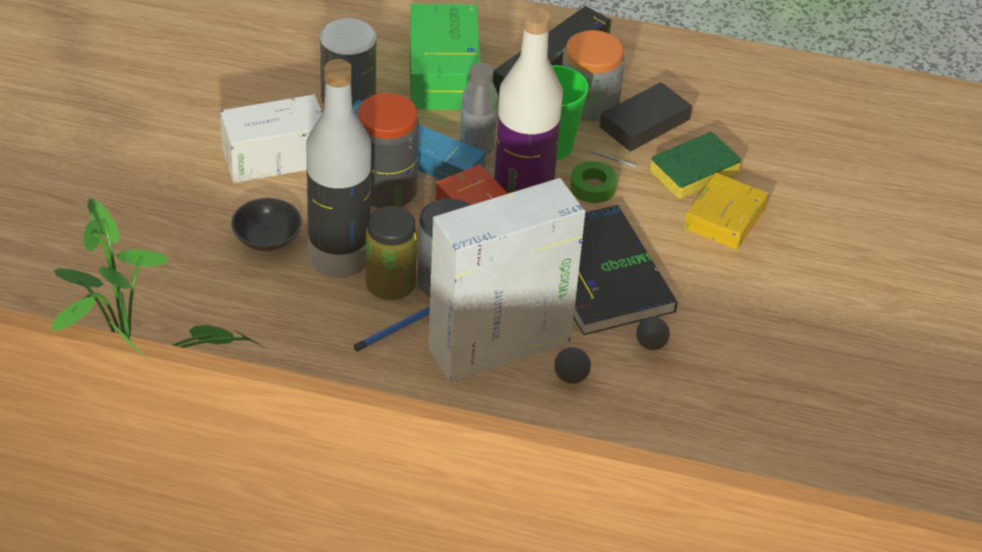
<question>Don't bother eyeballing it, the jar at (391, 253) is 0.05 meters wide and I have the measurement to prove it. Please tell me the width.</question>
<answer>0.05 meters</answer>
